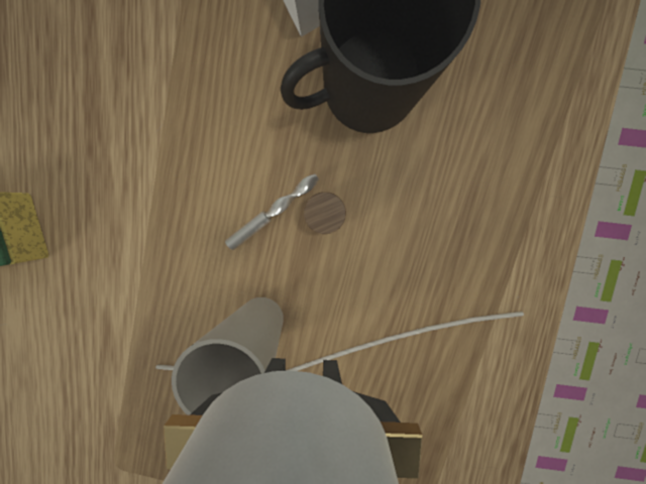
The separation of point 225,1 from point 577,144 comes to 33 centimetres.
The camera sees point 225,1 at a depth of 23 centimetres.
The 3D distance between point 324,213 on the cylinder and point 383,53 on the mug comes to 15 centimetres.
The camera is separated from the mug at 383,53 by 22 centimetres.
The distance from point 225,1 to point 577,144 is 33 centimetres.
